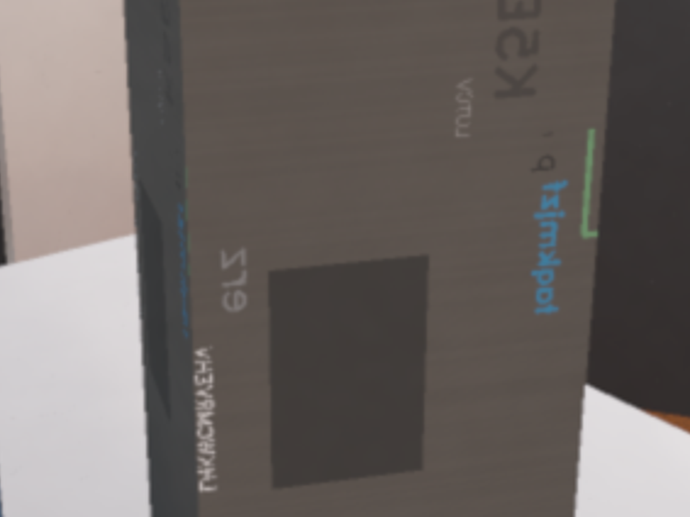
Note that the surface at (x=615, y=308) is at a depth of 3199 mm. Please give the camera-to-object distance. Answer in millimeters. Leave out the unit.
3199
